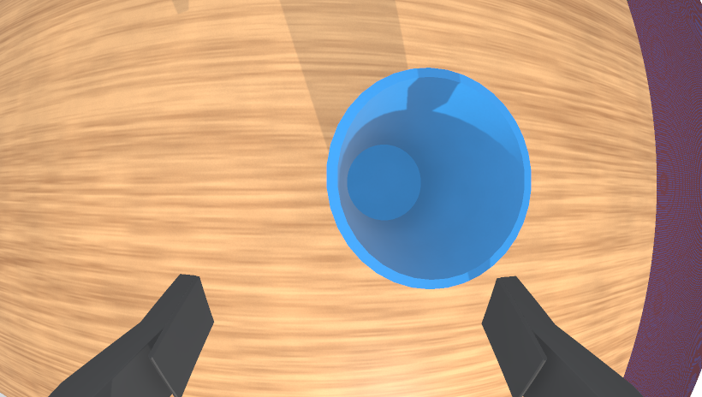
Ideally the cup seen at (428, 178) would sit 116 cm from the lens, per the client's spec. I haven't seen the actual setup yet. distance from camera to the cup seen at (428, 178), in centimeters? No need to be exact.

16

